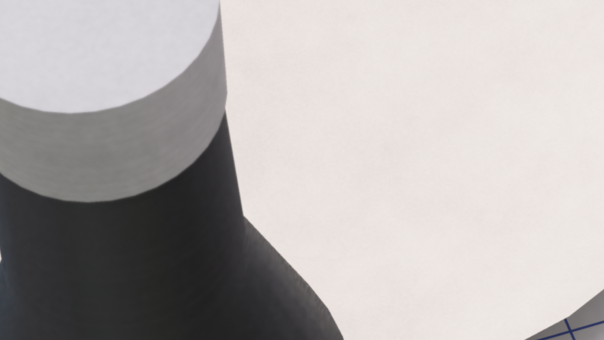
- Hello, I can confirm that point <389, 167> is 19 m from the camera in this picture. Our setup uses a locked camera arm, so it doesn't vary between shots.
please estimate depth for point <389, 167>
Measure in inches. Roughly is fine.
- That 19 m doesn't fit this picture. I'd estimate 19 in.
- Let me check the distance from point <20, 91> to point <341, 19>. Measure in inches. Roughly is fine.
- 12 in
